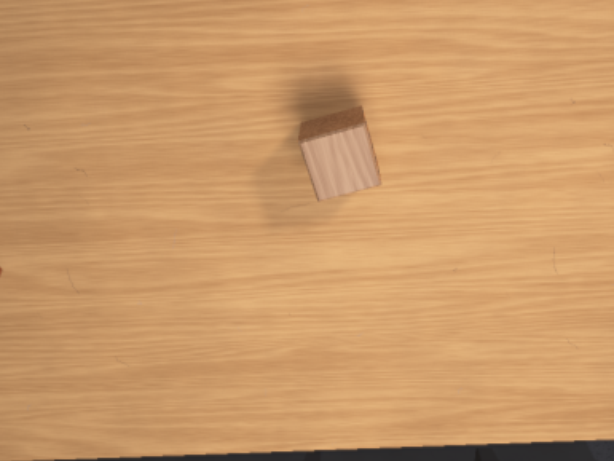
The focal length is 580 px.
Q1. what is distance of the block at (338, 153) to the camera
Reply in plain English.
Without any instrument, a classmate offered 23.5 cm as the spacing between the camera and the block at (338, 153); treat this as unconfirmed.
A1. Maybe 28.6 cm.

